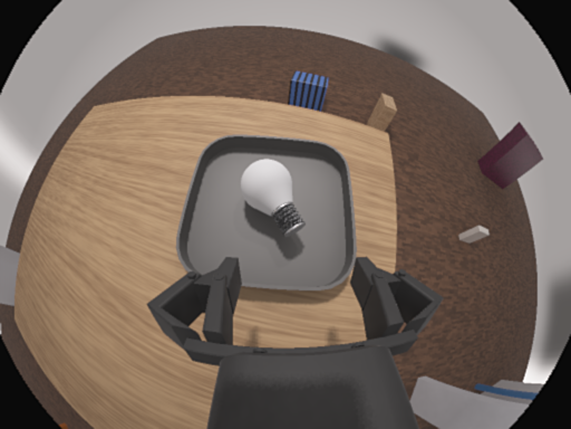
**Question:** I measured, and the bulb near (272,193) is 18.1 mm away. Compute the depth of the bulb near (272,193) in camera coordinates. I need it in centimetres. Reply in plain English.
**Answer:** 18.1 mm can't be right. It looks like about 18.1 cm.

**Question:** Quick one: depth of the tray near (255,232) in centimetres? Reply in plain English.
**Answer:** The depth is 21.4 cm.

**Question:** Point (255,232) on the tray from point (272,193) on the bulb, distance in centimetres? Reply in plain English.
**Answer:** ~5.6 cm

